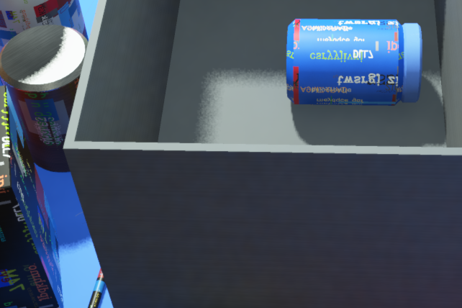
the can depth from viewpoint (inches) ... 29.4
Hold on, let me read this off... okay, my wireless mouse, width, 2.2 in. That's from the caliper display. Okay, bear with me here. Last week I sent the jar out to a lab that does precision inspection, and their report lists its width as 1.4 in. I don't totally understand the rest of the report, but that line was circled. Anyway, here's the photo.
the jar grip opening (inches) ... 1.4
